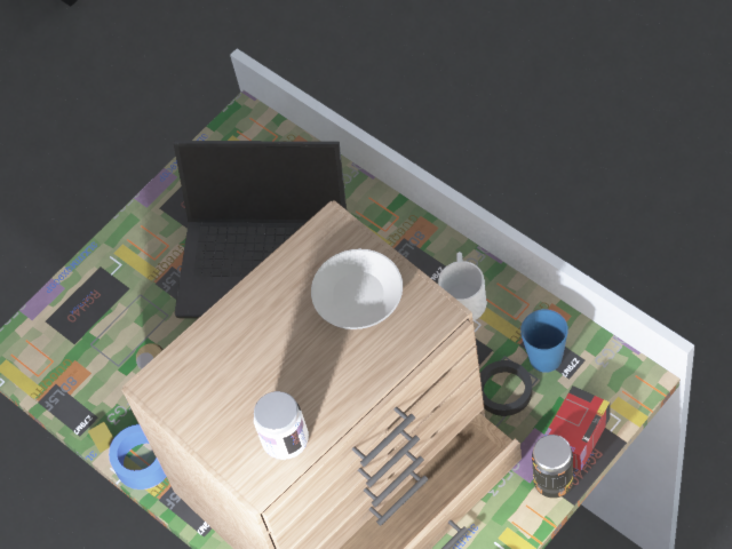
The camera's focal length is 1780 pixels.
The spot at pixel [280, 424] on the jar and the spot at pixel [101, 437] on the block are 0.67 meters apart.
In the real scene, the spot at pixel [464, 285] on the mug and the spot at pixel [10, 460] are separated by 1.48 meters, point to point.
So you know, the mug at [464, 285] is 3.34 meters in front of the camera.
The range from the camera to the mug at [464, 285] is 3.34 meters.
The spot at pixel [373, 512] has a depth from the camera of 3 meters.
